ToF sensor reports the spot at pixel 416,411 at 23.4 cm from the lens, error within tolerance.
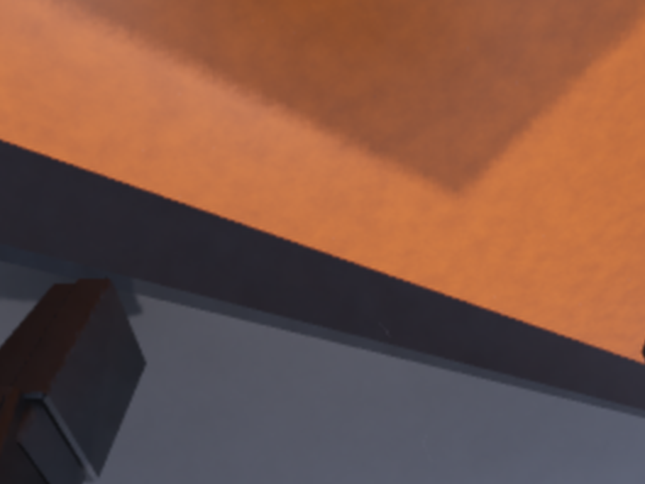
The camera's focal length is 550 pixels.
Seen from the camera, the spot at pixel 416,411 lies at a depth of 23.4 cm.
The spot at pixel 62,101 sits 132.8 cm from the camera.
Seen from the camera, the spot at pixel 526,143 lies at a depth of 159.2 cm.
